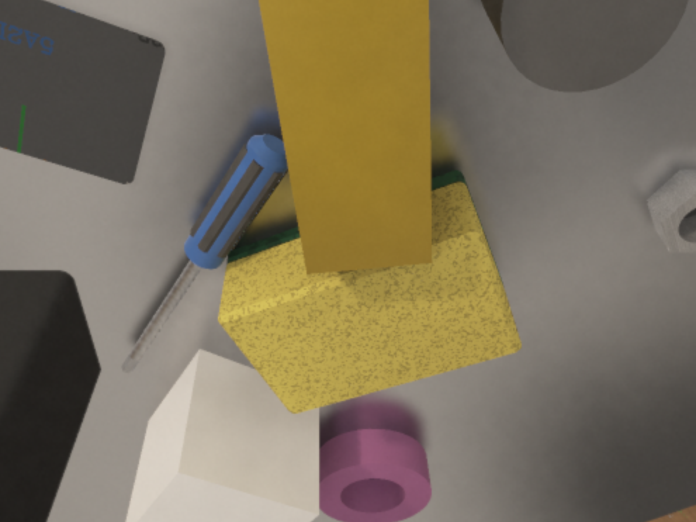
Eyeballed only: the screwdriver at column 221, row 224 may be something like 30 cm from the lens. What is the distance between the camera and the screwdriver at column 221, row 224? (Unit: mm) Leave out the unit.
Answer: 220
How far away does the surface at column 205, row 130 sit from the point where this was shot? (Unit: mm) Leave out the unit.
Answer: 215
